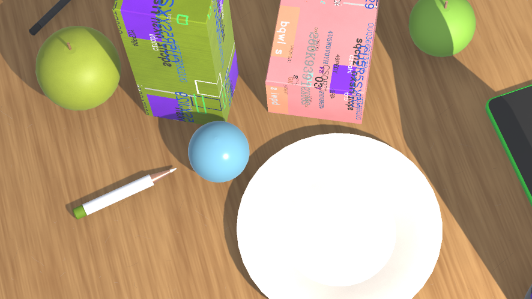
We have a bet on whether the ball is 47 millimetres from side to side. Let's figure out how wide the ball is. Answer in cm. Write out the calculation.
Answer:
Depth: about 98.7 cm
Endpoints: (197, 173), (240, 130)
Apparent span = sqrt((240 - 197)^2 + (173 - 130)^2) = 61 px
Focal length: about 1090 px
True span = depth * apparent span / focal length = 98.7 * 61 / 1090 = 5.5 cm
